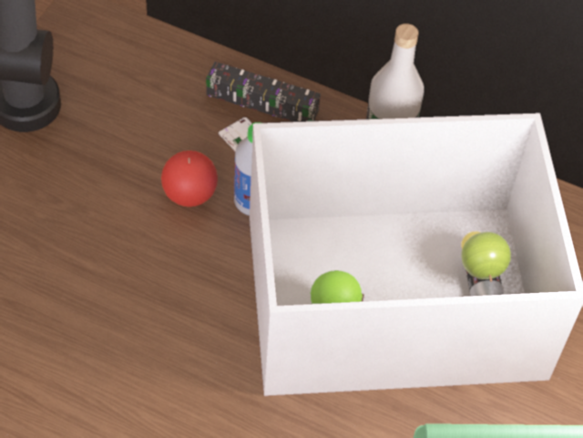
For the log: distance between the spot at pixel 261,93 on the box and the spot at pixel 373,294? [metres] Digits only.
0.38
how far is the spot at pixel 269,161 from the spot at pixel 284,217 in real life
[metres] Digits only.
0.14
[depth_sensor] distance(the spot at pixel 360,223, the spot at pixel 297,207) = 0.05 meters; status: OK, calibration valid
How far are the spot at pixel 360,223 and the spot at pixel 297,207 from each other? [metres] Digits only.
0.05
